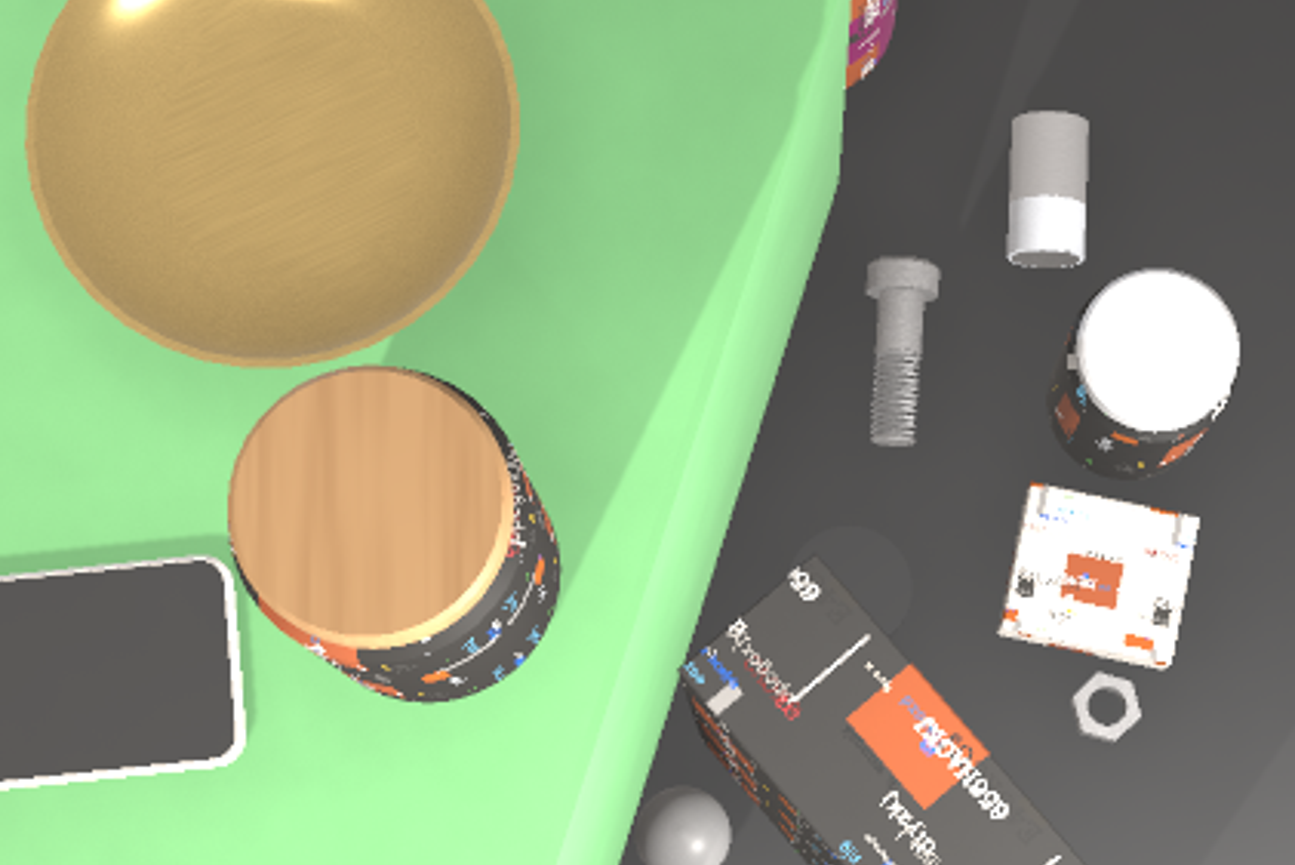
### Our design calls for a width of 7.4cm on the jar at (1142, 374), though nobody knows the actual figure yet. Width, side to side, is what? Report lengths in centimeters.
6.5 cm

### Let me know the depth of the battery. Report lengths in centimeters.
122.3 cm

